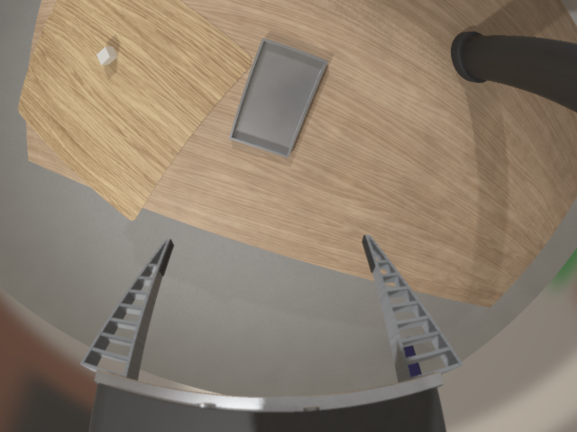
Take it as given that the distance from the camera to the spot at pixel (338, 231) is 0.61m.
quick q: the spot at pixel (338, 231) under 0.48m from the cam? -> no
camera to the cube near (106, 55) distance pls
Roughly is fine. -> 0.34m
